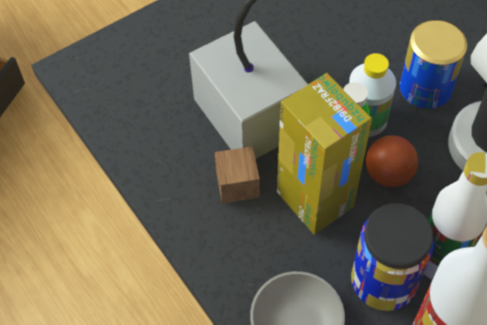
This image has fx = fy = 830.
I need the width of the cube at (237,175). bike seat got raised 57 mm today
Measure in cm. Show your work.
Distance ≈ 103.8 cm
Endpoints: (217, 178), (257, 171)
Span in pixels = sqrt((257 - 217)^2 + (178 - 171)^2) = 41 px
True span = distance * span in pixels / focal length = 103.8 * 41 / 830 = 5.1 cm
